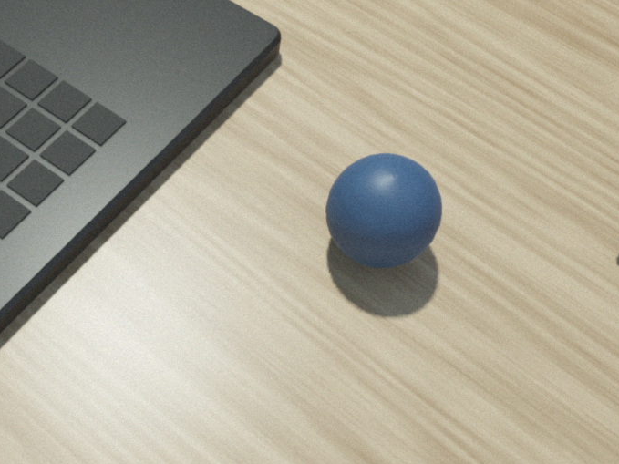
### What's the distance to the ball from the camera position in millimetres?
~298 millimeters.

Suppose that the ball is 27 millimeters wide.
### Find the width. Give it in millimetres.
27 millimeters.

